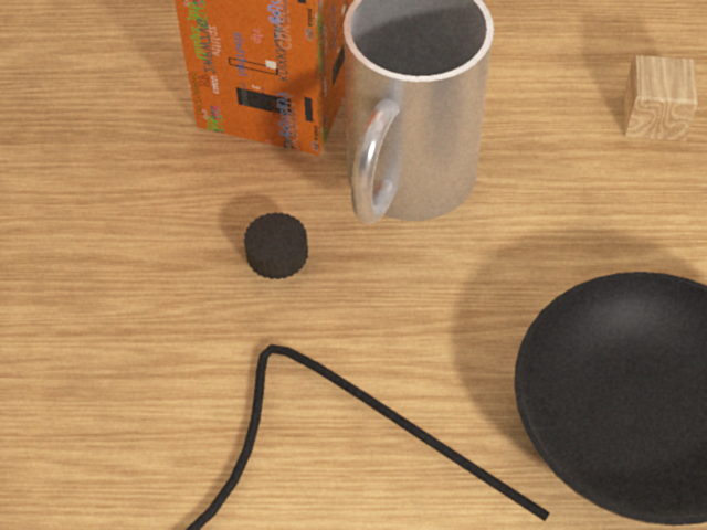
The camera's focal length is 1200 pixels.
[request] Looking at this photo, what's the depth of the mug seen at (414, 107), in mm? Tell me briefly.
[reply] The mug seen at (414, 107) has a depth from the camera of 542 millimeters.
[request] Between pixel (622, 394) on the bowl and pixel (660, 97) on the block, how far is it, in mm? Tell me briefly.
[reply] Straight-line distance, pixel (660, 97) on the block to pixel (622, 394) on the bowl: 164 millimeters.
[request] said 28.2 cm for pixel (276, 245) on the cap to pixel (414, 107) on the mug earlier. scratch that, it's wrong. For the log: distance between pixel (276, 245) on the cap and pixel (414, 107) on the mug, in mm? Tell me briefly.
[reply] Straight-line distance, pixel (276, 245) on the cap to pixel (414, 107) on the mug: 100 millimeters.
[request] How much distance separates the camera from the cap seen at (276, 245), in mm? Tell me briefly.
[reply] The distance from the camera to the cap seen at (276, 245) is 587 millimeters.
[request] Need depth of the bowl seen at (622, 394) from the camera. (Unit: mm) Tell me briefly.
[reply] Measured from the camera, the bowl seen at (622, 394) is 549 millimeters away.
